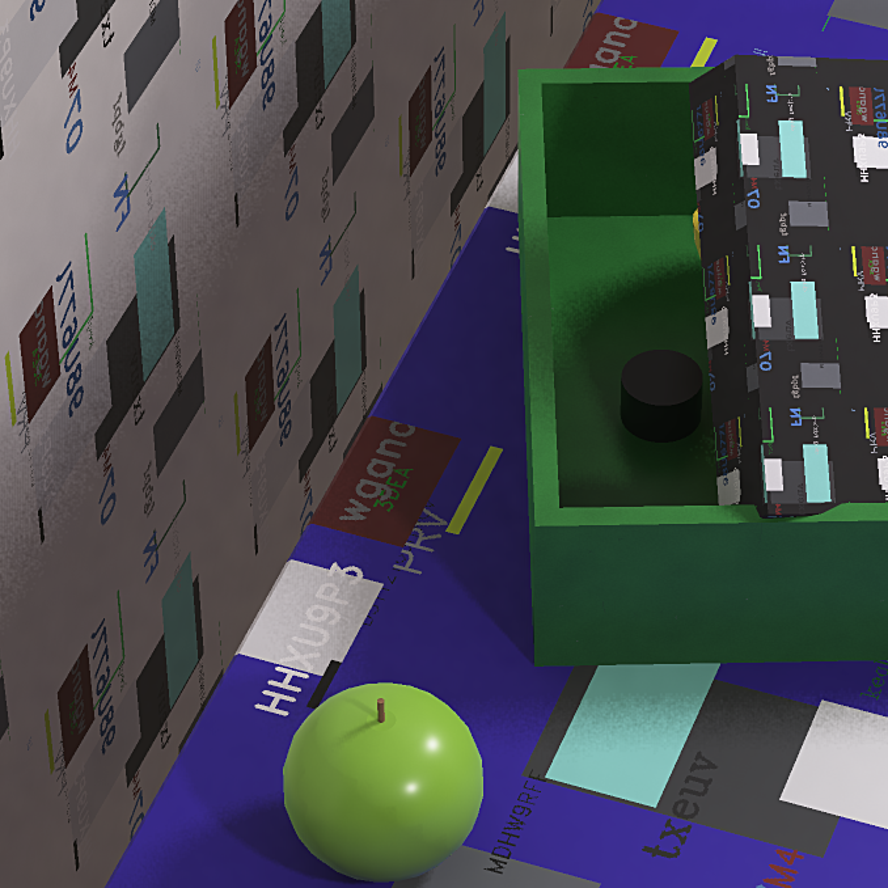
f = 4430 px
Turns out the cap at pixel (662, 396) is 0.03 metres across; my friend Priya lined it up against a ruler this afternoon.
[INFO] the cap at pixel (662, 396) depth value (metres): 1.66
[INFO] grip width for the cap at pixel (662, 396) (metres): 0.03
